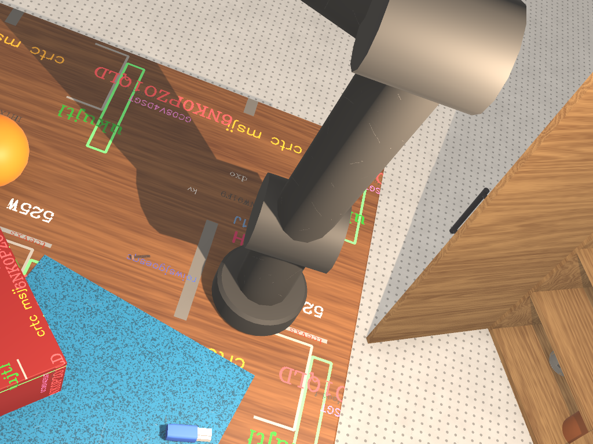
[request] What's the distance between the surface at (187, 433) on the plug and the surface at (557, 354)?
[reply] 1100 mm
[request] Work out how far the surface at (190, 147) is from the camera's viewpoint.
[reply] 1061 mm
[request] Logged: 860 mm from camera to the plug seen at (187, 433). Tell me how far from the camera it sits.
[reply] 860 mm
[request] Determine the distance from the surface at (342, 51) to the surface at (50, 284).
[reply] 1619 mm
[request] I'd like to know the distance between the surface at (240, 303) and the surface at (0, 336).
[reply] 263 mm
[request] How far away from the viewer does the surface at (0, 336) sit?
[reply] 796 mm
